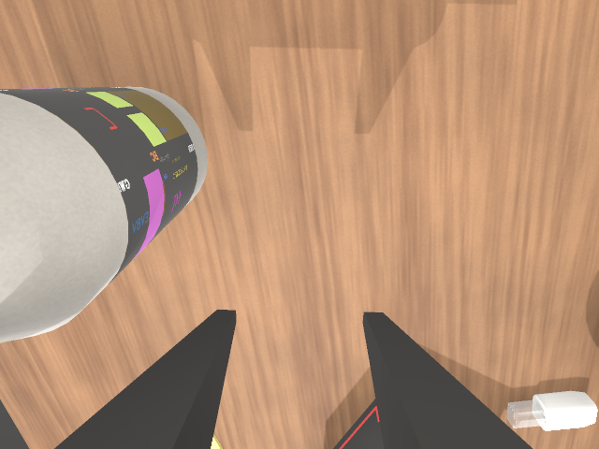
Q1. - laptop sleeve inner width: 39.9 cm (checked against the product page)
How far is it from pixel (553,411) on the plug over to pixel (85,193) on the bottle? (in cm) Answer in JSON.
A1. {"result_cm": 23.1}

